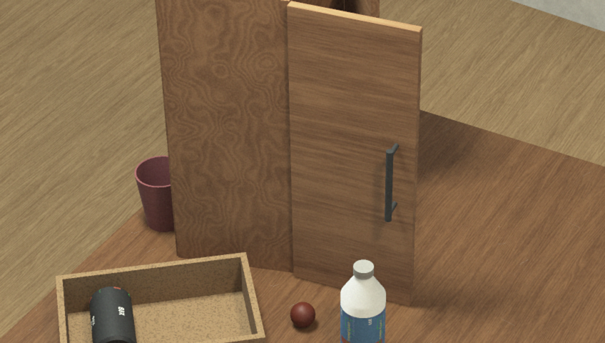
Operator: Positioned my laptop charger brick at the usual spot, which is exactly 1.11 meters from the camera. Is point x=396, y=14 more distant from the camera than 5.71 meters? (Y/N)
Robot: N.
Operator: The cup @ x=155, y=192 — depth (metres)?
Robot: 2.46
